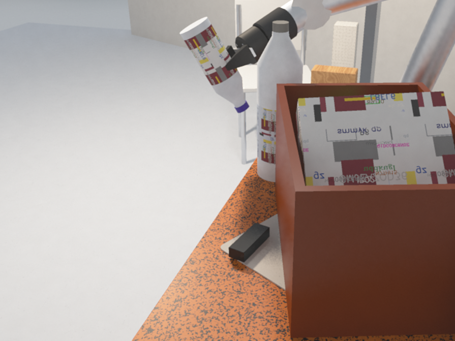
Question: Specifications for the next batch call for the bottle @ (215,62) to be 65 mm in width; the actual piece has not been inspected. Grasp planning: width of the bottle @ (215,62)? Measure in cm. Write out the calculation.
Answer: Distance from the camera ~ 108.6 cm
Endpoints: (205, 75), (228, 60)
Size in the image = sqrt((228 - 205)**2 + (75 - 60)**2) = 27 px
Focal length ~ 530 px
Physical size = distance from the camera * size in the image / focal length = 108.6 * 27 / 530 = 5.5 cm
